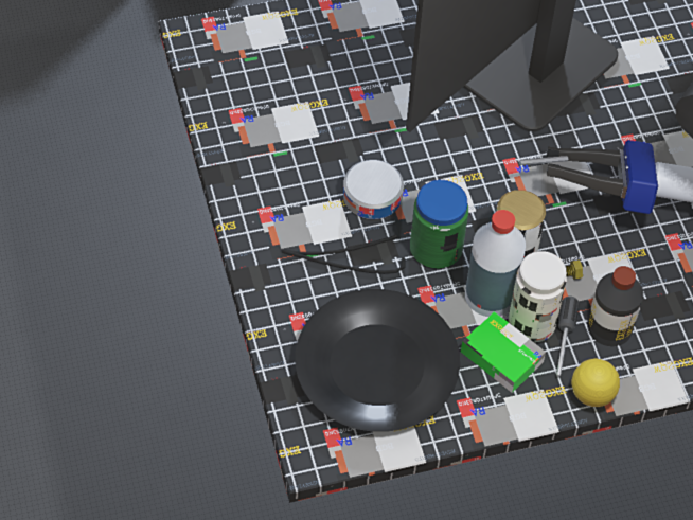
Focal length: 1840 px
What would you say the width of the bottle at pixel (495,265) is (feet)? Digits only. 0.2
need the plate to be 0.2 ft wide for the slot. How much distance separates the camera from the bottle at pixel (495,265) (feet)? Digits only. 8
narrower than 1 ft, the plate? Yes
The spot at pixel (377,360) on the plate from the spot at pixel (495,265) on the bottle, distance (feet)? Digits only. 0.7
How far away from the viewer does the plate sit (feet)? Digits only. 8.1
